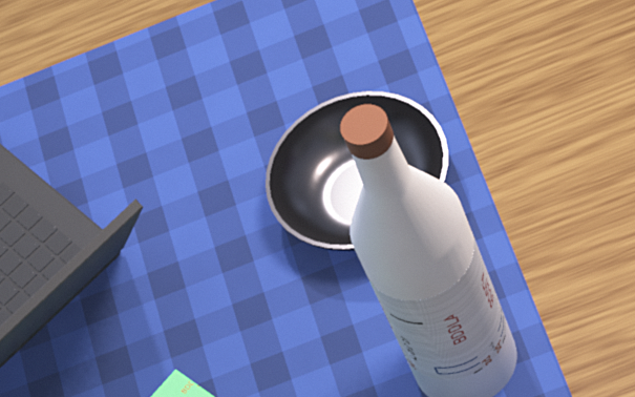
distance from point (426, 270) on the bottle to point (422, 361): 0.12 m.
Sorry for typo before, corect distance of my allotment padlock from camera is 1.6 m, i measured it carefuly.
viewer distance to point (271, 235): 1.83 m.
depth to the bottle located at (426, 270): 1.56 m.
